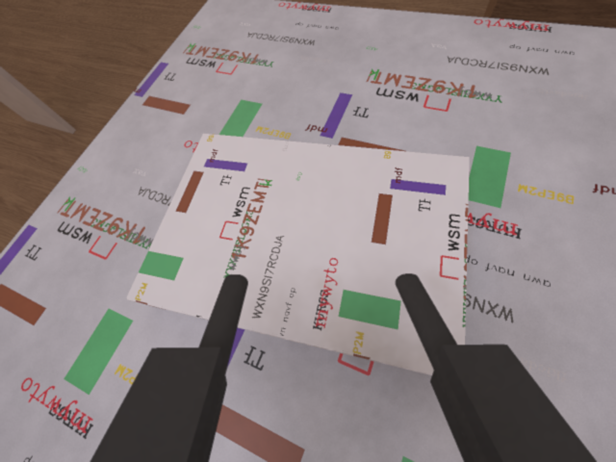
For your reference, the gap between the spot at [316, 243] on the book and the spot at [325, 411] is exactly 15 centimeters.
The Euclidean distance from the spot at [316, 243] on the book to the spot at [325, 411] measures 15 centimeters.
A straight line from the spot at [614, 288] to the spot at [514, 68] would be 29.5 centimeters long.
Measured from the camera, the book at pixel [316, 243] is 28.1 centimeters away.
